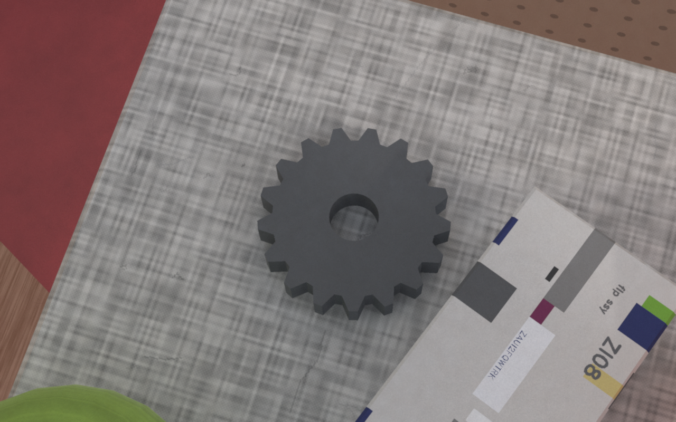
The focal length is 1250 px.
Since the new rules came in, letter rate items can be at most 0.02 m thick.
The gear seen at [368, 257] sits 0.32 m from the camera.
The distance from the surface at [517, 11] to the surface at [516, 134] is 0.34 m.
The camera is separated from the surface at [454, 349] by 0.29 m.
